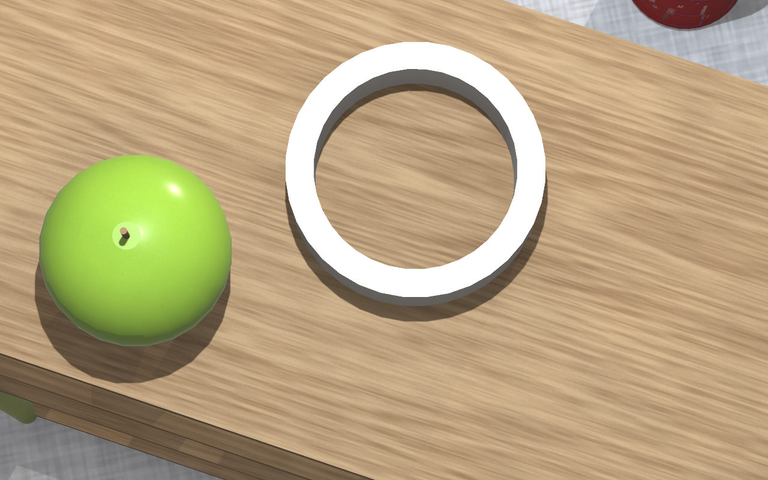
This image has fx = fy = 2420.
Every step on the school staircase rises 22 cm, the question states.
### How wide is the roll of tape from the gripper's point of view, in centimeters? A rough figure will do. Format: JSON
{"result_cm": 10}

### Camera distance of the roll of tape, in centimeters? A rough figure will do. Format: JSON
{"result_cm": 91}

